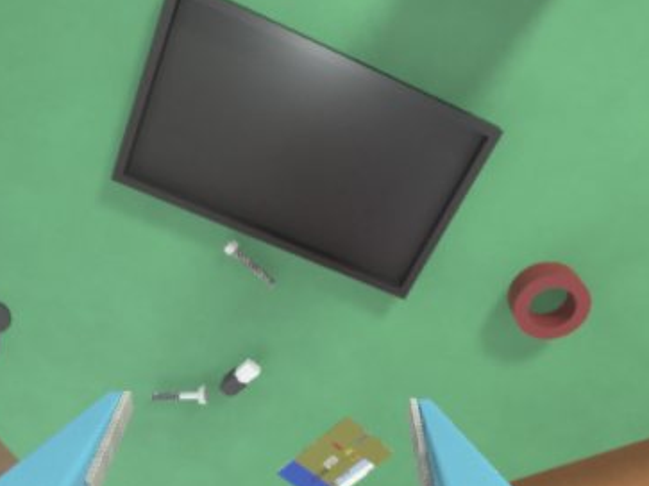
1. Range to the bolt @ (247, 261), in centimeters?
41.8cm
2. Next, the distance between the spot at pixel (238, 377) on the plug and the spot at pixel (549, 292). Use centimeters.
23.3cm
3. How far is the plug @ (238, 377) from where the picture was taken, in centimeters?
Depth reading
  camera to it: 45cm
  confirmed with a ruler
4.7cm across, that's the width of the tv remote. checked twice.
45cm
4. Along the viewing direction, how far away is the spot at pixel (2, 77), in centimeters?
37.4cm
